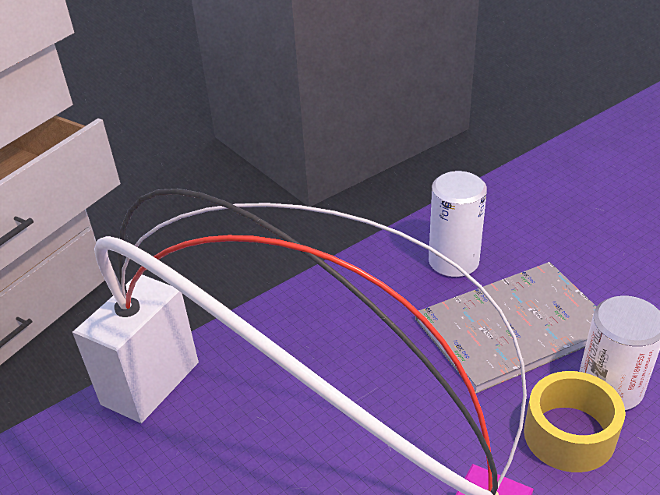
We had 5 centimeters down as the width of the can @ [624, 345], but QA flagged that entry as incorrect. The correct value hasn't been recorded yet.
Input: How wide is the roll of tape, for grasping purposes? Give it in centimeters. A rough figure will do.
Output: 9 centimeters.
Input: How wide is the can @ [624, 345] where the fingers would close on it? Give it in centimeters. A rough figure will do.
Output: 7 centimeters.
